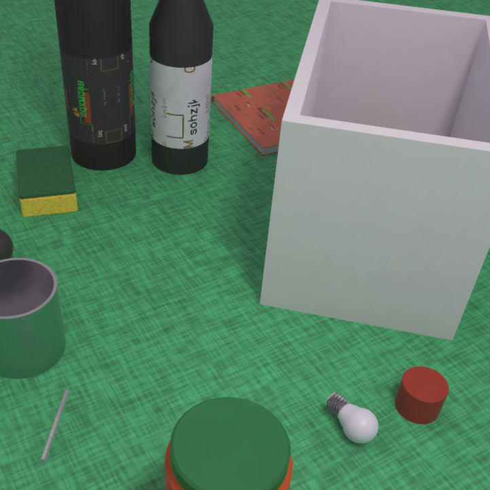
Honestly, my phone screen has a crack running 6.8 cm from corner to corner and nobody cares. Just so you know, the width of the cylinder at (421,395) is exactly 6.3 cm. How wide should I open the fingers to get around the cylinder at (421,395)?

6.3 cm

